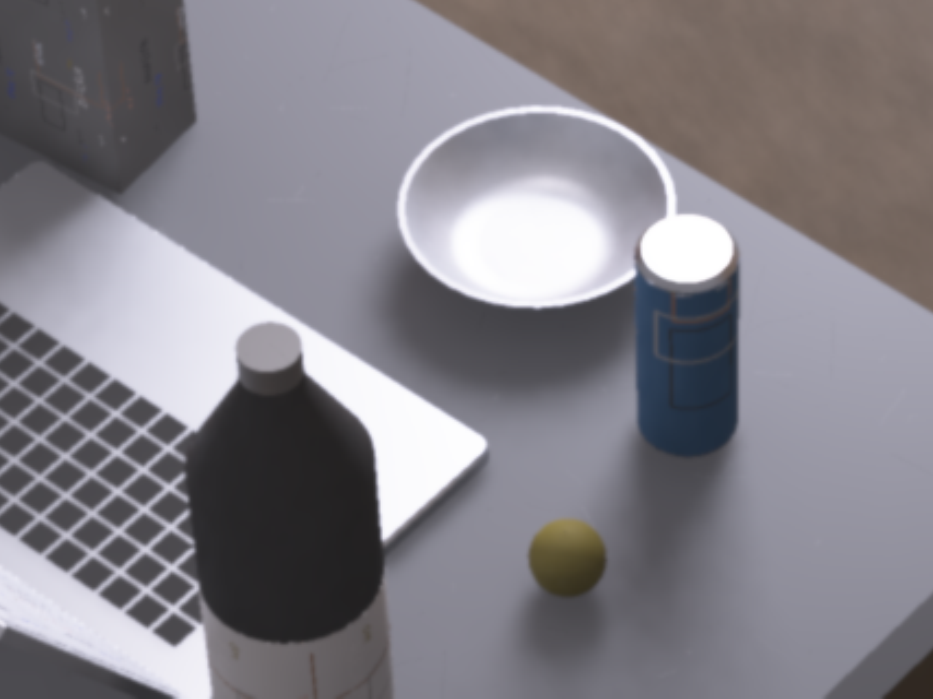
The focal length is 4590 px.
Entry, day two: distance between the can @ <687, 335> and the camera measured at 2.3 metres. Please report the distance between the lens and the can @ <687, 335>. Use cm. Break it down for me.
Distance ≈ 230.0 cm, as given
So the depth is 230.0 cm.
